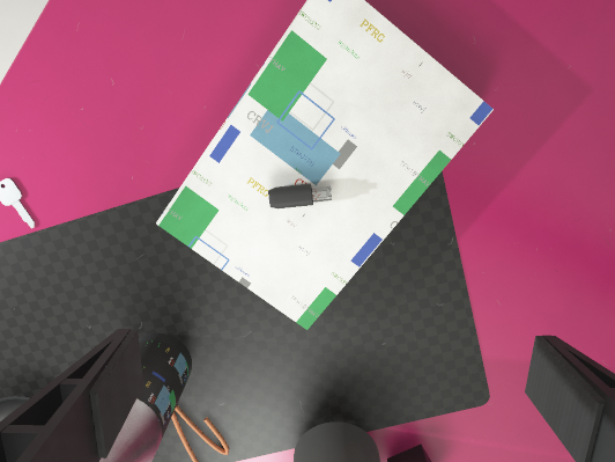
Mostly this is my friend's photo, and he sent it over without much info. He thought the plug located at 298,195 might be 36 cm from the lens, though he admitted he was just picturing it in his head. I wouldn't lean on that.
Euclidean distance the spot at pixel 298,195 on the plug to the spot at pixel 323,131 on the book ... 5 cm
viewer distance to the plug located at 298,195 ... 39 cm
